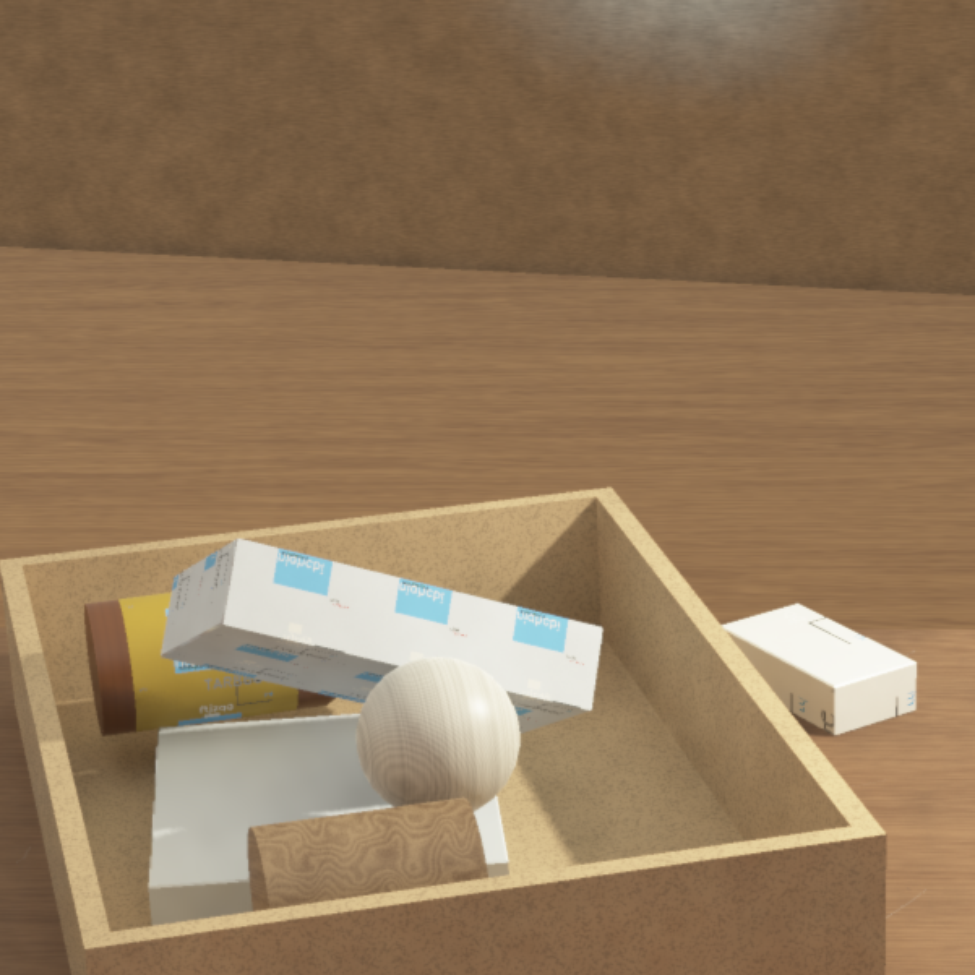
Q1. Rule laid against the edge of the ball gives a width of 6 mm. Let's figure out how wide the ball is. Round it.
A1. 6 mm can't be right. It looks like about 6 cm.

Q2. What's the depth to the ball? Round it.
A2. It's 121 cm away.

